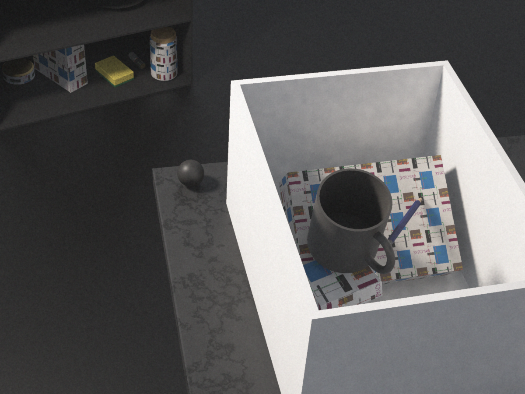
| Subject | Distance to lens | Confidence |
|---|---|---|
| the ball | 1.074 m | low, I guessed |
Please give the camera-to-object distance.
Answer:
Relative to the camera, the ball sits at a depth of 1.352 m.
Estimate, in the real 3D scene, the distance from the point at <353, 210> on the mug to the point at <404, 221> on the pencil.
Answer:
As the crow flies, the point at <353, 210> on the mug to the point at <404, 221> on the pencil is 0.066 m.
